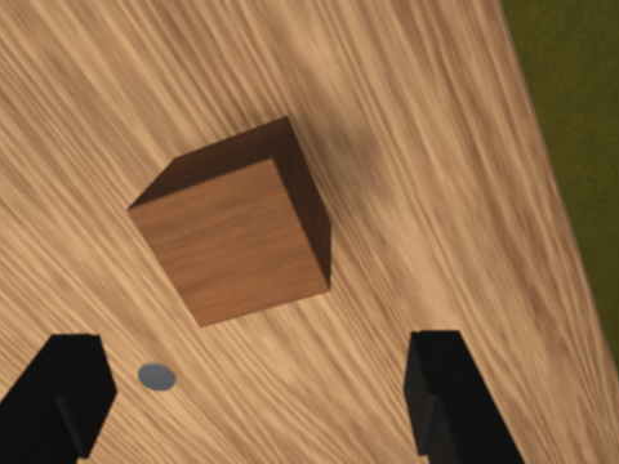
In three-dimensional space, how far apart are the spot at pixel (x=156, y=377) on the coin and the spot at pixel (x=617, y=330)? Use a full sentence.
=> A straight line from the spot at pixel (x=156, y=377) on the coin to the spot at pixel (x=617, y=330) would be 152.1 centimeters long.
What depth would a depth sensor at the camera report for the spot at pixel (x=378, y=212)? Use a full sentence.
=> Measured from the camera, the spot at pixel (x=378, y=212) is 22.4 centimeters away.
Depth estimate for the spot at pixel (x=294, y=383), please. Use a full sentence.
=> Along the camera's viewing axis, the spot at pixel (x=294, y=383) is 28.2 centimeters out.
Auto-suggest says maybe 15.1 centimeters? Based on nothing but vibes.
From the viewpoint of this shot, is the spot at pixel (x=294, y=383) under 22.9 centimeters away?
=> no
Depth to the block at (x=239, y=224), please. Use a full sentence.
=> The camera depth at the block at (x=239, y=224) is 16.5 centimeters.
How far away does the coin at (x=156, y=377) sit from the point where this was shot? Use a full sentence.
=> Seen from the camera, the coin at (x=156, y=377) lies at a depth of 28.2 centimeters.
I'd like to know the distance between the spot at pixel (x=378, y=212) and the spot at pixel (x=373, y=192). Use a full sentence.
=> As the crow flies, the spot at pixel (x=378, y=212) to the spot at pixel (x=373, y=192) is 1.1 centimeters.
